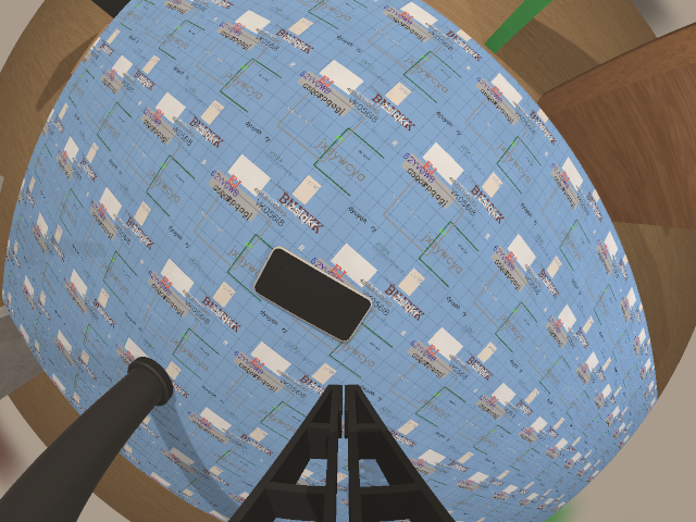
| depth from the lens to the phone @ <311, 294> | 336 millimeters |
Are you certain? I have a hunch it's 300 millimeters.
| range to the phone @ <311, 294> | 336 millimeters |
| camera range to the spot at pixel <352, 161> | 321 millimeters |
